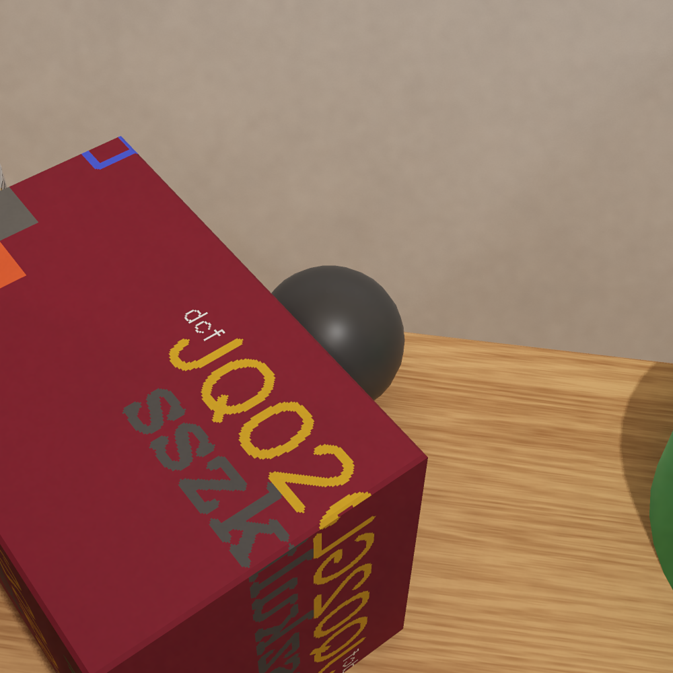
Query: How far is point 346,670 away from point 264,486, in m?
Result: 0.079
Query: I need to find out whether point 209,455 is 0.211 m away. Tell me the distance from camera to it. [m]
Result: 0.201
